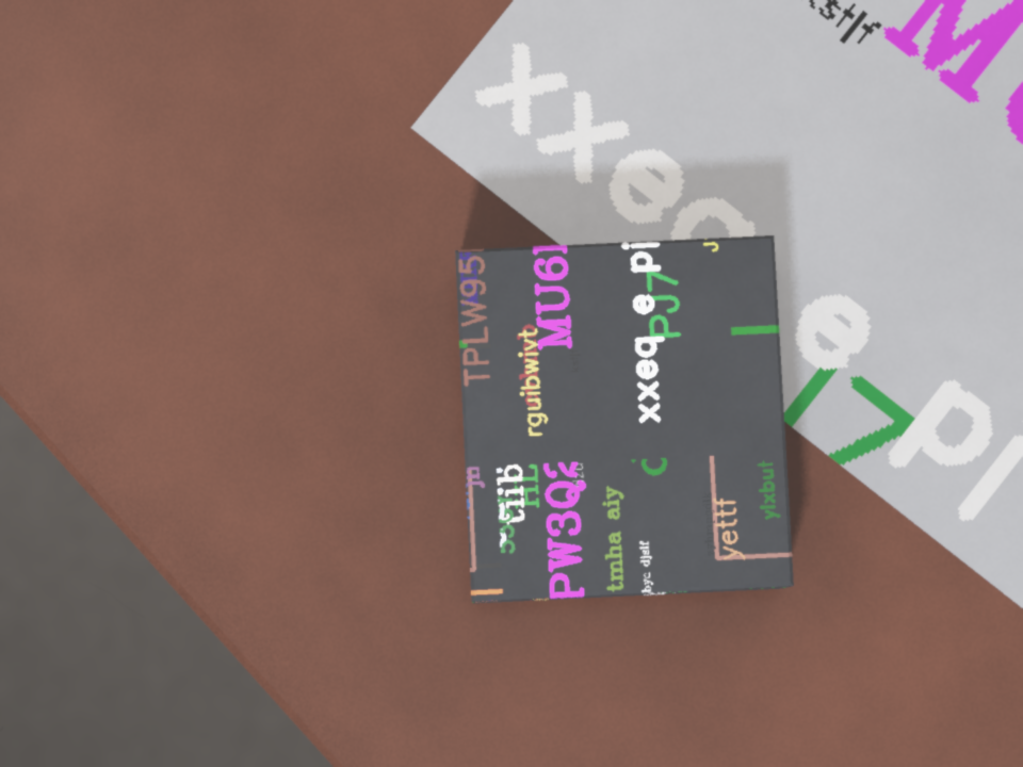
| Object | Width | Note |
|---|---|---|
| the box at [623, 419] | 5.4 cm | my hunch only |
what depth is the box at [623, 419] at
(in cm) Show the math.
True span ≈ 7.3 cm
Edges: (464, 426), (783, 411)
Span in the image = √((783 - 464)² + (426 - 411)²) = 319 px
Focal length ≈ 2940 px
Depth = focal length × true span / span in the image = 2940 × 7.3 / 319 = 67.3 cm
